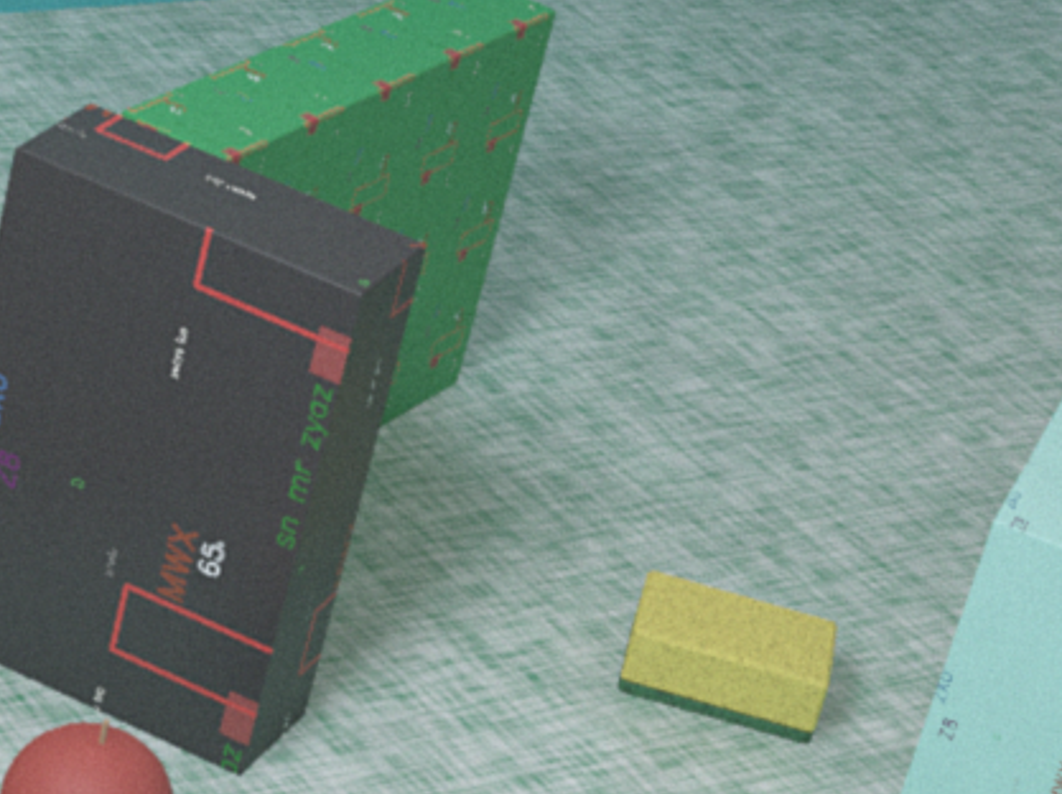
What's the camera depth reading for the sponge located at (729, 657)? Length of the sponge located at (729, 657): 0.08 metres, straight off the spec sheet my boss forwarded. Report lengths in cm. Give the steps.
True size = 8.0 cm (from the question)
Edge pixels: (633, 630), (829, 686)
Size in the image = √((829 - 633)² + (686 - 630)²) = 204 px
Focal length ≈ 4140 px
Distance = focal length × true size / size in the image = 4140 × 8.0 / 204 = 162.4 cm
